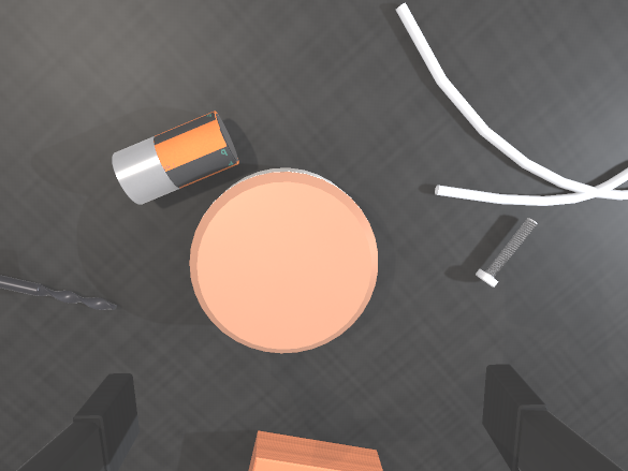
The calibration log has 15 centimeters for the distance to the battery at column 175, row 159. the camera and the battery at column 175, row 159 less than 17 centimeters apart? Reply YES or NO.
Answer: YES
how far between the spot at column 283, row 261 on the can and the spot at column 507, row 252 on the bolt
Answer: 9.6 centimeters
